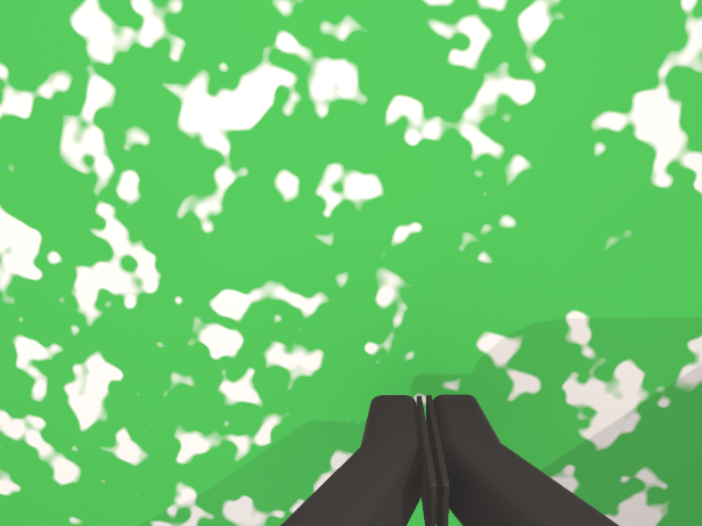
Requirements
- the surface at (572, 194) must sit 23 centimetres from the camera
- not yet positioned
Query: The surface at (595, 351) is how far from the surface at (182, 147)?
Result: The distance is about 9.7 centimetres.
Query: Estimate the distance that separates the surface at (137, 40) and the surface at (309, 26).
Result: Straight line: 3.4 centimetres.
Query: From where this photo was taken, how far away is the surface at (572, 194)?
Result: That's 11.1 centimetres.
